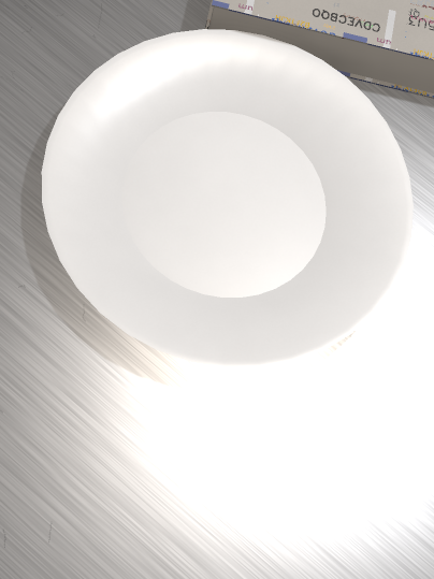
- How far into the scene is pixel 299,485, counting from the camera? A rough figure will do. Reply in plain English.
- Pixel 299,485 sits 45 centimeters from the camera.
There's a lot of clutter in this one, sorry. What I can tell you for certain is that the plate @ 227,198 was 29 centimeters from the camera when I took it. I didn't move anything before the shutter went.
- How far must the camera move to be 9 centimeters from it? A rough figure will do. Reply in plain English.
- Going by the figure you gave, it's 20 centimeters.
